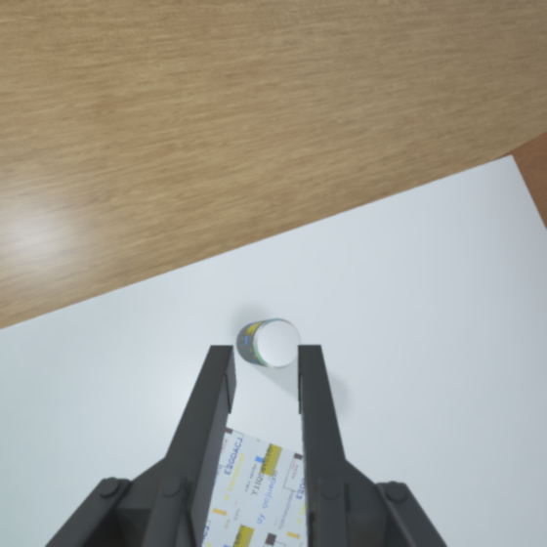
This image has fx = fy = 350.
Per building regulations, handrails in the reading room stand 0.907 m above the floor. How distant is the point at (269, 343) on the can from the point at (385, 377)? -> approx. 0.29 m
